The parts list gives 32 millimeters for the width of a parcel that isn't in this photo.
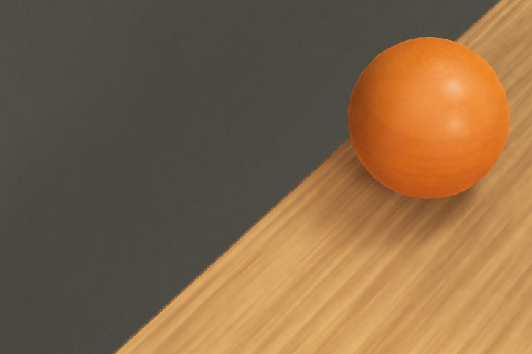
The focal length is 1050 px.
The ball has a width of 64 millimeters.
